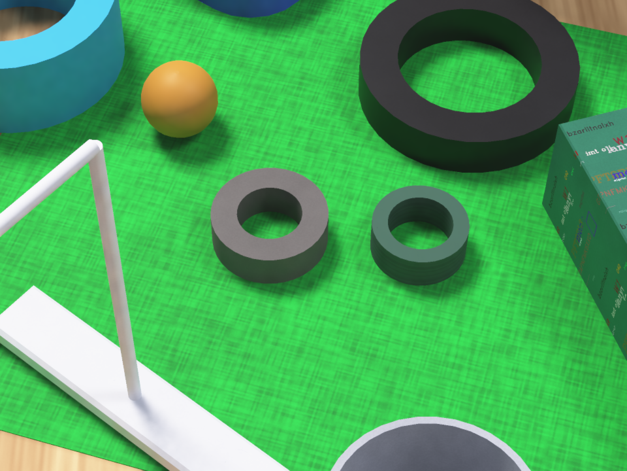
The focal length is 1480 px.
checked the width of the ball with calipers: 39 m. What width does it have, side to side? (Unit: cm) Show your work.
39 m can't be right, so I'll go by the picture.
Distance ≈ 75.8 cm
Endpoints: (152, 126), (206, 71)
Apparent size = sqrt((206 - 152)^2 + (126 - 71)^2) = 77 px
Physical size = distance * apparent size / focal length = 75.8 * 77 / 1480 = 3.9 cm
